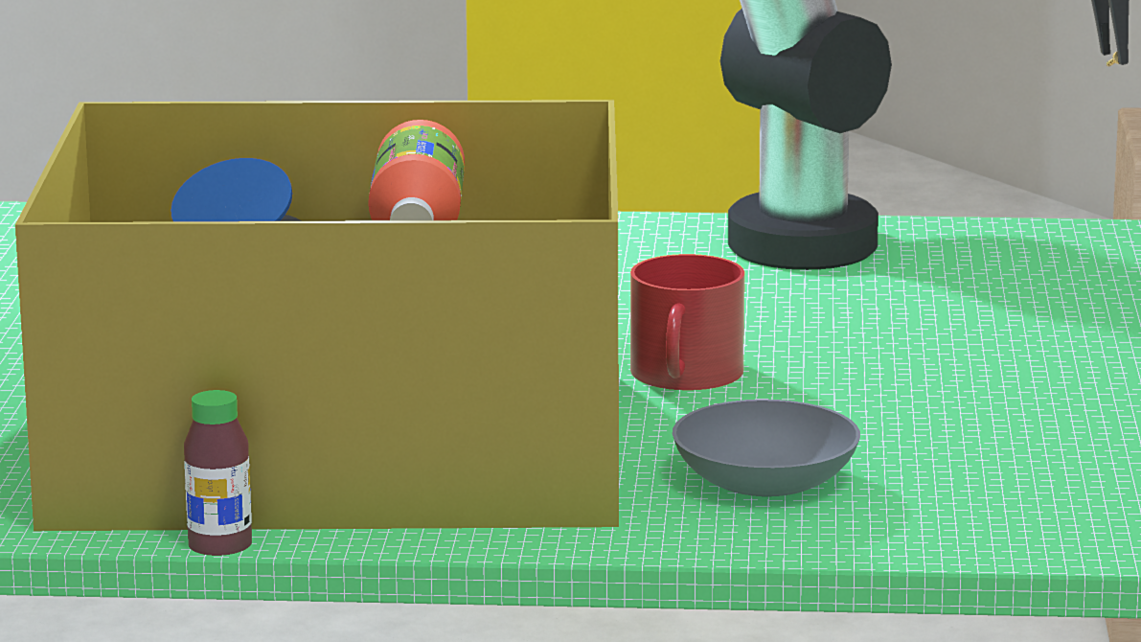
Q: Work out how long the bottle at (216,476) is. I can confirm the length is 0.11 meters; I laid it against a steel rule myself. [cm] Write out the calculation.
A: Real span ≈ 11.0 cm (your figure)
No estimate is needed, so the answer is 11.0 cm.
